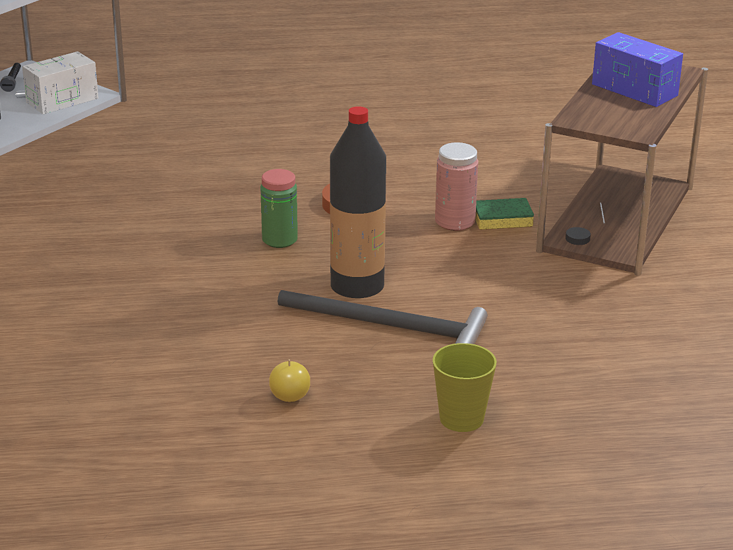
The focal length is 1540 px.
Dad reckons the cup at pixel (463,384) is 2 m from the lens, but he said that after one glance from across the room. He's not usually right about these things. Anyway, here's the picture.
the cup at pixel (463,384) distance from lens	2.12 m
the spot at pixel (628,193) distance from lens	2.77 m
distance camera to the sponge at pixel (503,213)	2.68 m
